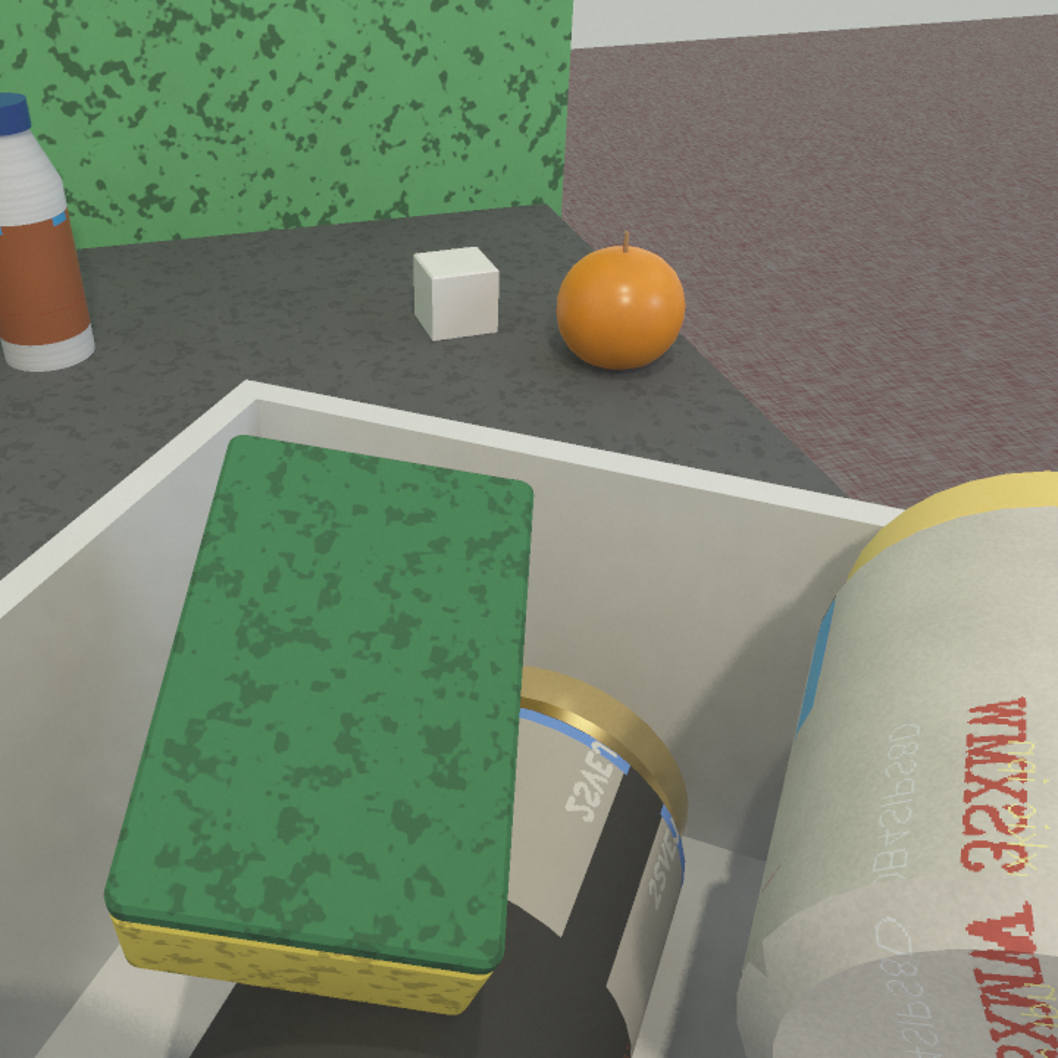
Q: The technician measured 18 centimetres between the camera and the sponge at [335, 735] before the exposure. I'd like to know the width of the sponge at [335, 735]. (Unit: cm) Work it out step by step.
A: Depth ≈ 18.0 cm, as given
Edge pixels: (159, 696), (516, 750)
Apparent size = √((516 − 159)² + (750 − 696)²) = 361 px
Focal length ≈ 1100 px
Physical size = depth × apparent size / focal length = 18.0 × 361 / 1100 = 5.9 cm
